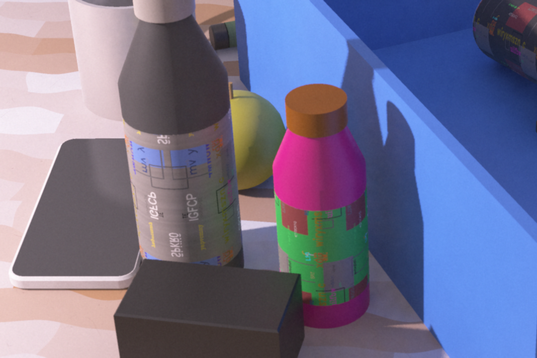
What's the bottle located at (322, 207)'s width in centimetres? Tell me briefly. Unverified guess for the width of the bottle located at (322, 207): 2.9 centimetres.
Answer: Width-wise, the bottle located at (322, 207) comes in at 4.5 cm.
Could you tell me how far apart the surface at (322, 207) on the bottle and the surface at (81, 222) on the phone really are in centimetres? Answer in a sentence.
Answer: As the crow flies, the surface at (322, 207) on the bottle to the surface at (81, 222) on the phone is 18 cm.
